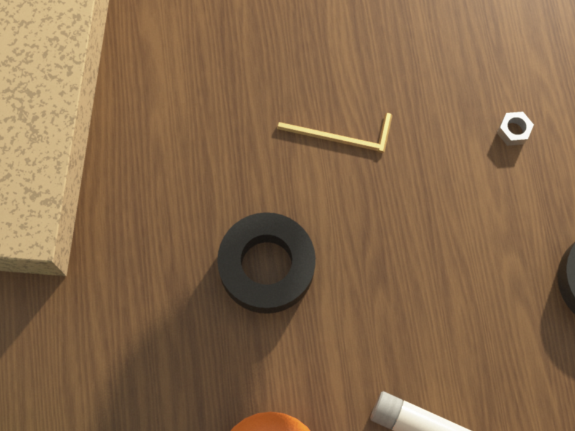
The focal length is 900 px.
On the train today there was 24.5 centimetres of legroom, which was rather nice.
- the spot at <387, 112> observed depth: 60.9 centimetres
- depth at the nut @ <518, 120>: 60.3 centimetres
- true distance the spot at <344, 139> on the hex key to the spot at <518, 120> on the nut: 11.7 centimetres
